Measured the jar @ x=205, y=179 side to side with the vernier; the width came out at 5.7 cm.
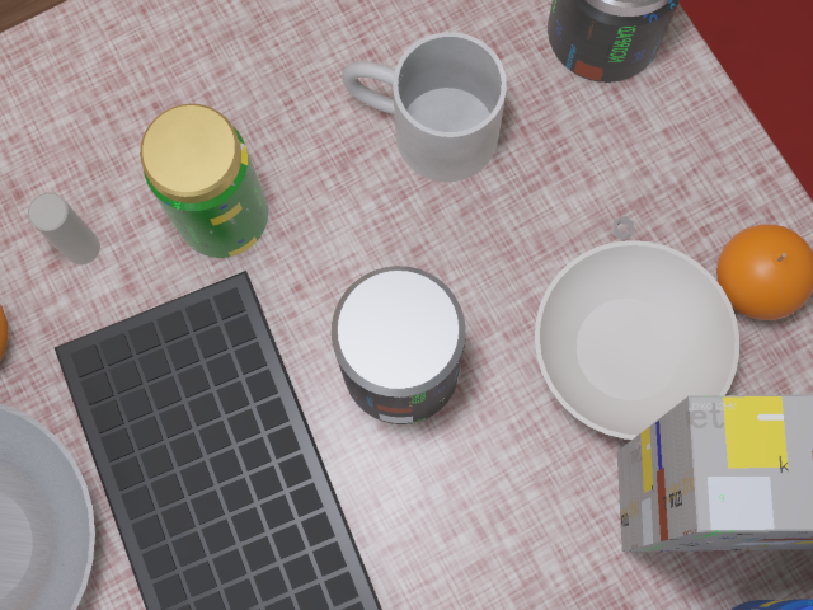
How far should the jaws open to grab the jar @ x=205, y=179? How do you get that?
True span ≈ 5.7 cm (your figure)
No estimate is needed, so the answer is 5.7 cm.
